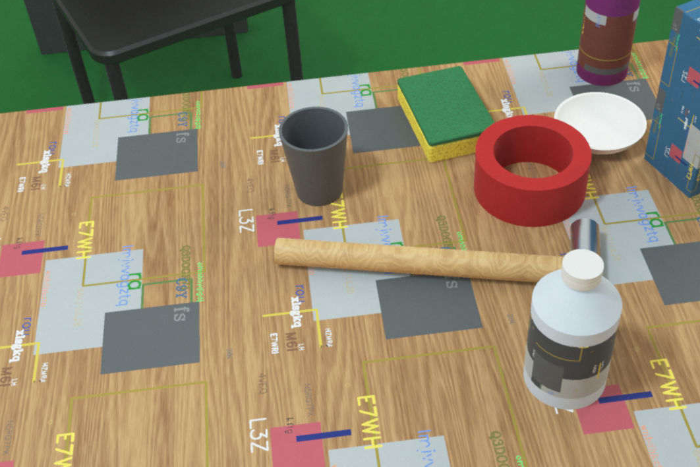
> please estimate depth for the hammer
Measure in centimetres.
91 centimeters
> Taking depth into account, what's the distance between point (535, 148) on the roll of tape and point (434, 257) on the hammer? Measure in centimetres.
18.6 centimeters
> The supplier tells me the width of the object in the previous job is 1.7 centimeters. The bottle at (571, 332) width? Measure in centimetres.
6.5 centimeters
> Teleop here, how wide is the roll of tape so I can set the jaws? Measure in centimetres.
10.6 centimeters
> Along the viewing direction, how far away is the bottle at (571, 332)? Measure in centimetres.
75.1 centimeters
